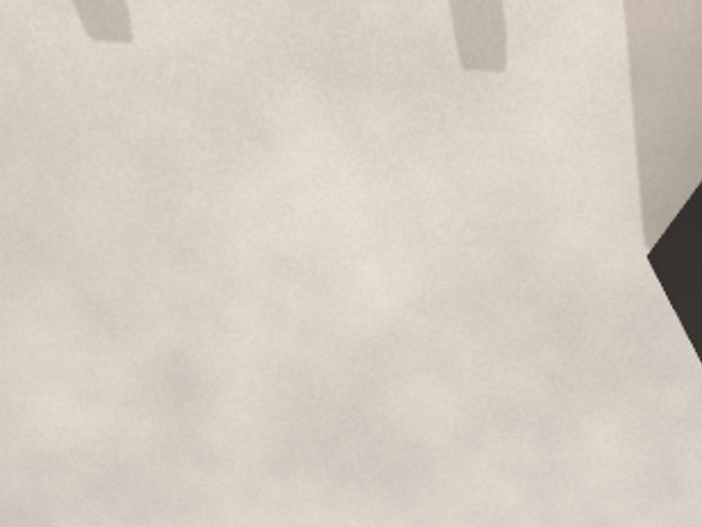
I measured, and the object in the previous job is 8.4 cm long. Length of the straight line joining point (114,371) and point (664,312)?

about 12.6 cm

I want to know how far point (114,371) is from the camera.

about 18.5 cm

